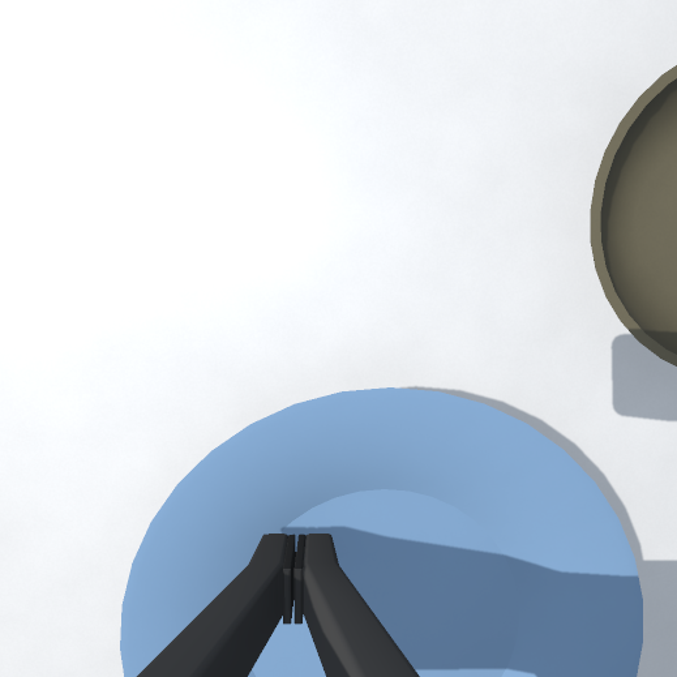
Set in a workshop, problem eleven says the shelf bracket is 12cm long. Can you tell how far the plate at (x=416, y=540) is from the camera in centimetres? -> 17.5cm
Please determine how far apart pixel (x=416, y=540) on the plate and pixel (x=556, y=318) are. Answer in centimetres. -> 8.6cm
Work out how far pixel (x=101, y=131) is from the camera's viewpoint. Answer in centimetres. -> 15.9cm
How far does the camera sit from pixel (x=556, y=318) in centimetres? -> 17cm
